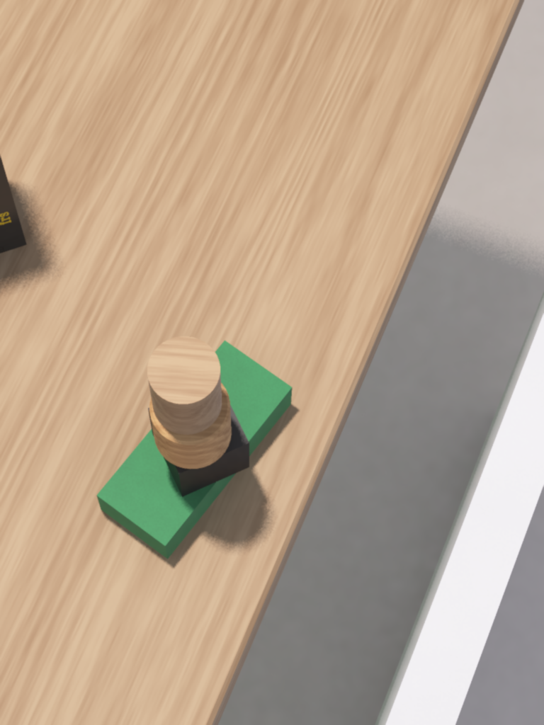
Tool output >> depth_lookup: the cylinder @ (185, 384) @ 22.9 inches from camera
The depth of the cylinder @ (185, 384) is 22.9 inches.
